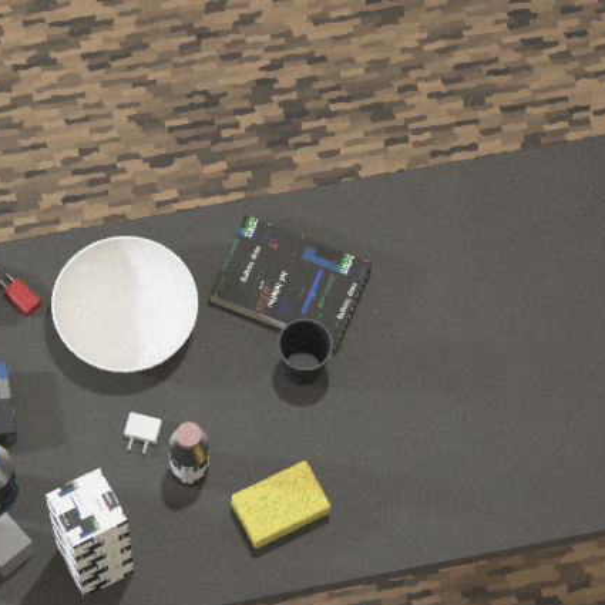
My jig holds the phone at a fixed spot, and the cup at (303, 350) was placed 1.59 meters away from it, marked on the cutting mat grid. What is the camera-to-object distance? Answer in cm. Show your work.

Depth = 159.0 cm (your figure)
No estimate is needed, so the answer is 159.0 cm.
